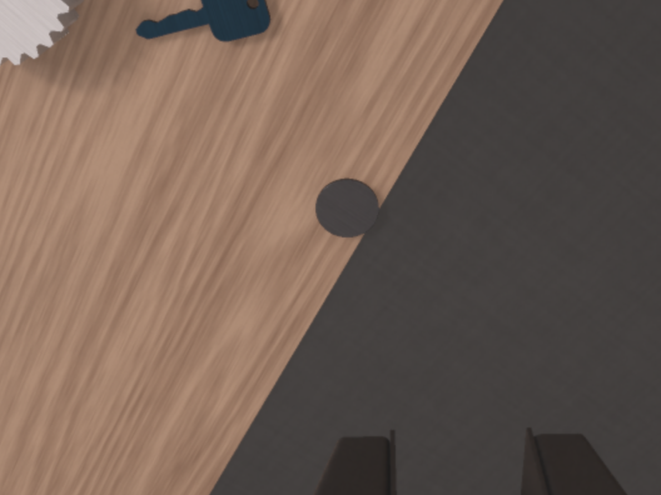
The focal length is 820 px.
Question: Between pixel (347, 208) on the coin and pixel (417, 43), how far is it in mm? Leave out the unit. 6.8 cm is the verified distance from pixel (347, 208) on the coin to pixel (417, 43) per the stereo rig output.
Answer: 68

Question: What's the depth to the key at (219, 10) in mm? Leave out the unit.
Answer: 285

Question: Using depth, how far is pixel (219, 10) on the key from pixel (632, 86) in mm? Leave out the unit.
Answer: 150

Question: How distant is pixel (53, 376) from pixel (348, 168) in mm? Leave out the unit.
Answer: 160

